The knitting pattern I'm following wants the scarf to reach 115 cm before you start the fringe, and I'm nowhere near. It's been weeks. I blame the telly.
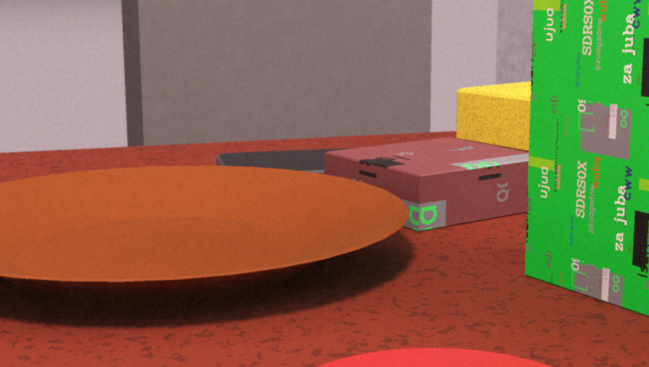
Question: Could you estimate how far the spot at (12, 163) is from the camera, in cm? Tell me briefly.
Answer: About 67.8 cm from the camera.

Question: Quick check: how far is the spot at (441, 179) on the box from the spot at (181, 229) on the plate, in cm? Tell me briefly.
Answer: Looks like 12 cm.

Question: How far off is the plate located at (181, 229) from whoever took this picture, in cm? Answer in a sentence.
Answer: Its depth is about 48.7 cm.

